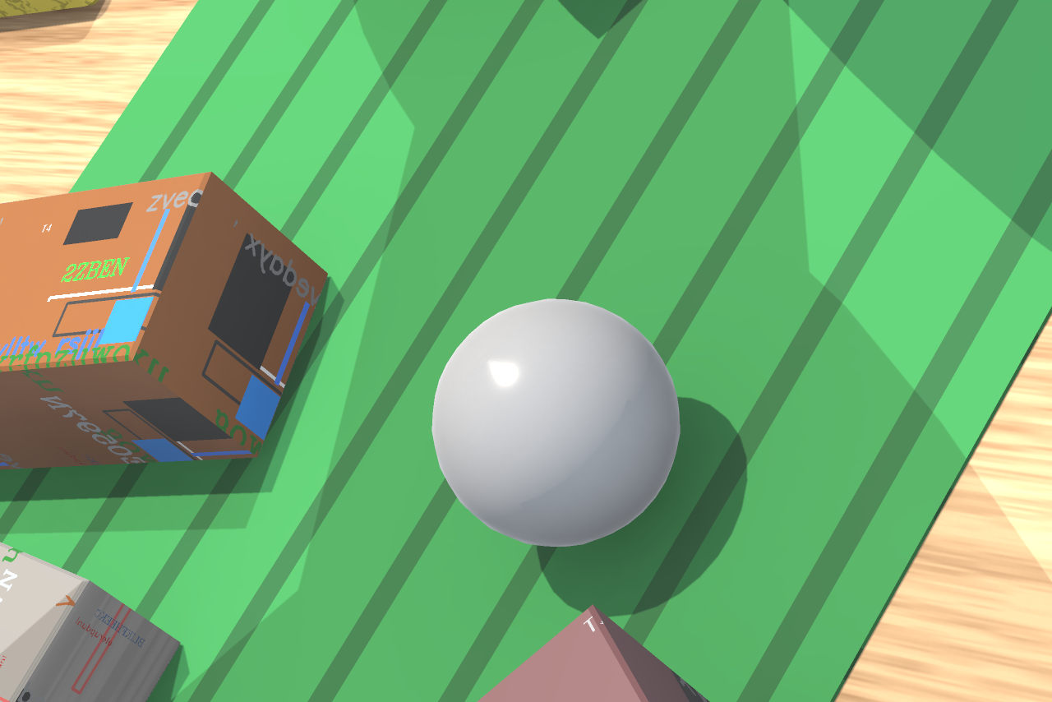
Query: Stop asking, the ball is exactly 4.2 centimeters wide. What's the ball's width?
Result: 4.2 centimeters
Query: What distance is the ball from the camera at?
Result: 41.3 centimeters
